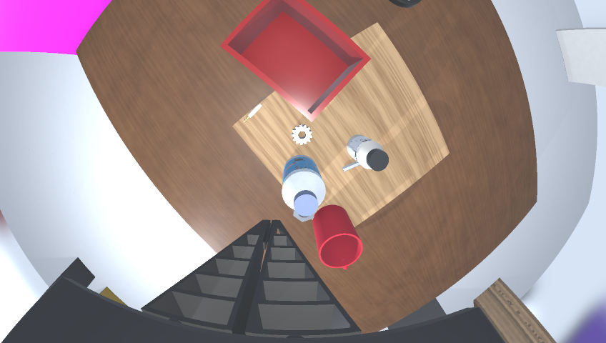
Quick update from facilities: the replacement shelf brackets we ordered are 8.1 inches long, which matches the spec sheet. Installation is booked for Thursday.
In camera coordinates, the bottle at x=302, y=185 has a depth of 11 inches.
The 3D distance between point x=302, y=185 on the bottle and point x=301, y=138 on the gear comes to 4.1 inches.
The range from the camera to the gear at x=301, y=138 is 14.1 inches.
